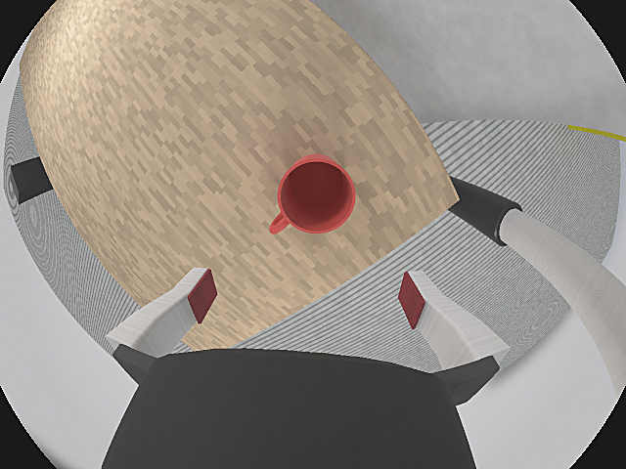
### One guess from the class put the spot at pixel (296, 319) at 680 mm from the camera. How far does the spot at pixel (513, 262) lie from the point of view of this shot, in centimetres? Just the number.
125.9

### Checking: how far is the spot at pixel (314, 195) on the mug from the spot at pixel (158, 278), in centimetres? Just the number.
35.8

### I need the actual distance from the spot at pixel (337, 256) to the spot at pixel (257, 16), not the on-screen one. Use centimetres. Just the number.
38.5

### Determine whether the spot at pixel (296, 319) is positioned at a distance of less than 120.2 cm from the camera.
no

